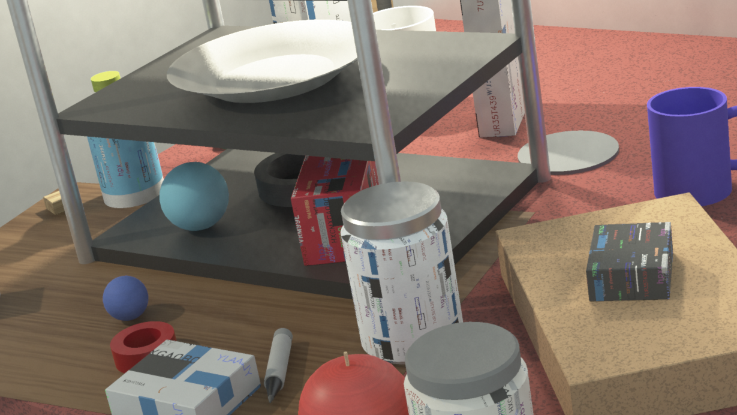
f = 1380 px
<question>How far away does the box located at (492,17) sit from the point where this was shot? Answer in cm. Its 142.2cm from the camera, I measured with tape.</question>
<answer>142.2</answer>
